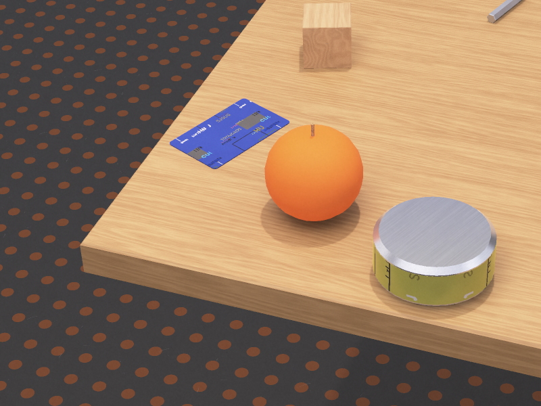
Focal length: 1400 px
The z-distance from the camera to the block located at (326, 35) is 46.4 in.
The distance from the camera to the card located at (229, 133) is 44.4 in.
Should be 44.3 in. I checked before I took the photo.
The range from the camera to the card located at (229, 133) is 44.3 in.
